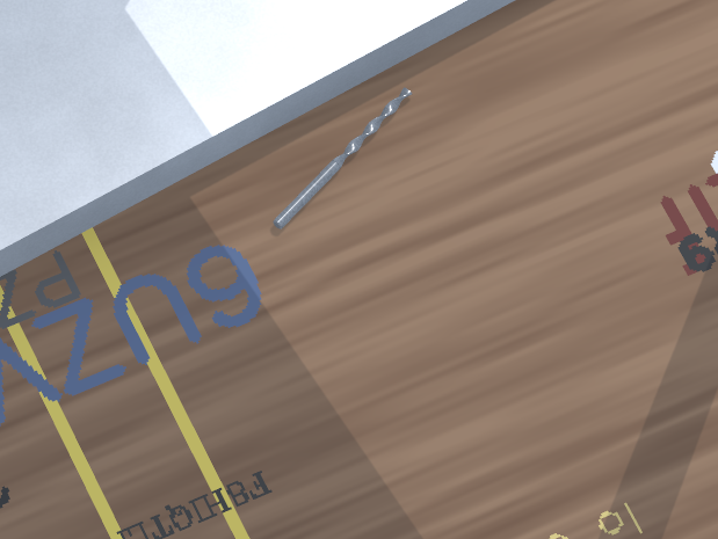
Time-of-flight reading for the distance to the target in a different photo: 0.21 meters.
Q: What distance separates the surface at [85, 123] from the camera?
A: 1.25 meters
